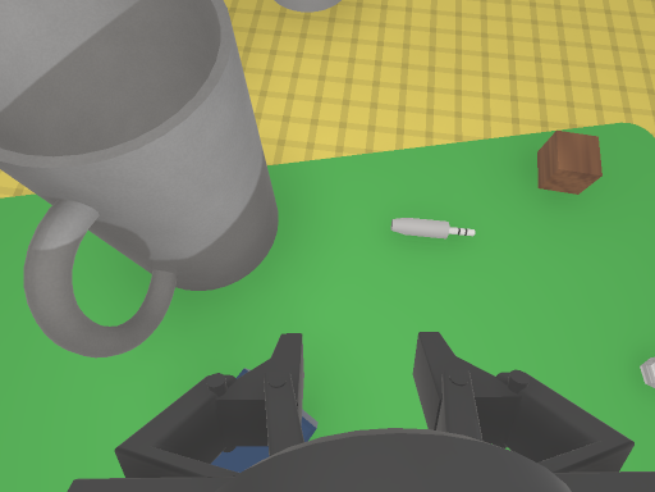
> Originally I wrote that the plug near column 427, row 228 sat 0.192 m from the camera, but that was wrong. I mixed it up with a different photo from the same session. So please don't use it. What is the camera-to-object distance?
Somewhere near 0.189 m.
